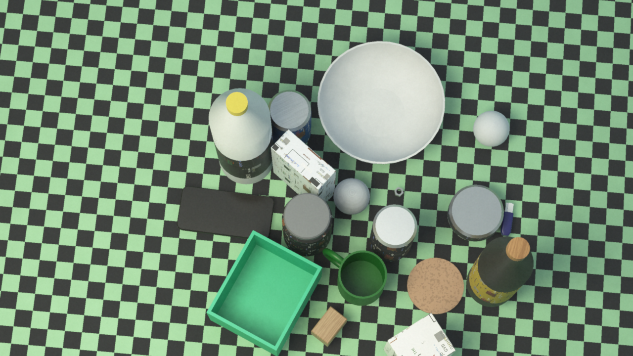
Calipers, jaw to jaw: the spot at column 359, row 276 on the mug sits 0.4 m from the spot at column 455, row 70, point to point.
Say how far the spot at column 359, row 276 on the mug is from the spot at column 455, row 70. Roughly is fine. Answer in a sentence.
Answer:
I get 0.4 m.
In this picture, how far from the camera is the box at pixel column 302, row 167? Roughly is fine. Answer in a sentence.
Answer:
That's 2.2 m.
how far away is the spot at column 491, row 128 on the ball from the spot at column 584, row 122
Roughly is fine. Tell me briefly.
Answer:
Straight line: 0.2 m.
